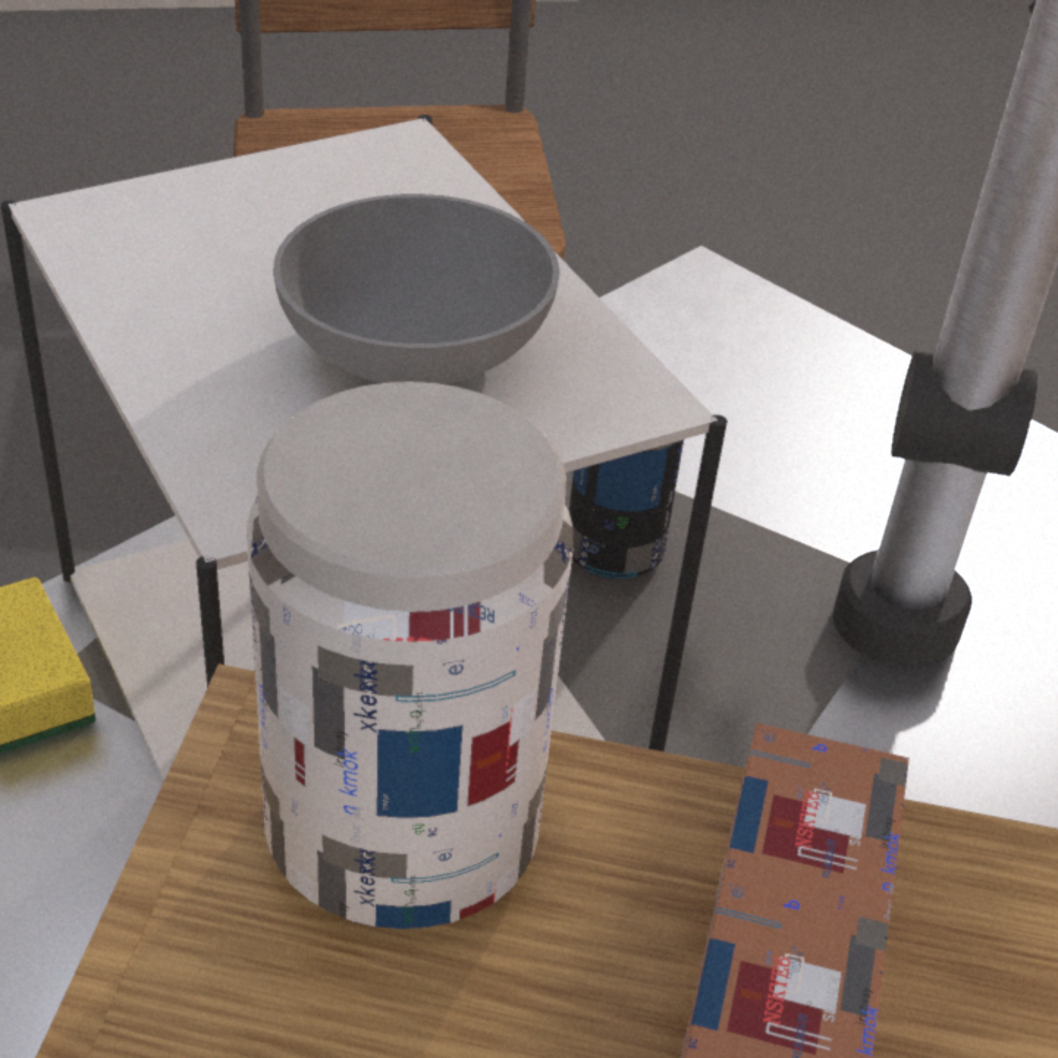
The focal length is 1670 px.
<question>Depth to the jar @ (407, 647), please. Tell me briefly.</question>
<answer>The depth at the jar @ (407, 647) is 41 cm.</answer>
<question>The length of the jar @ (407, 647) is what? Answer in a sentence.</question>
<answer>The overall length of the jar @ (407, 647) works out to 15.8 cm.</answer>
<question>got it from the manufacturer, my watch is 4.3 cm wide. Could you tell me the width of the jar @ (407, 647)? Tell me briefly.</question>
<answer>For the jar @ (407, 647), the width is 8.1 cm.</answer>
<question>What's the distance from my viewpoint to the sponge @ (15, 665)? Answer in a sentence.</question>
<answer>The sponge @ (15, 665) has a depth from the camera of 93.6 cm.</answer>
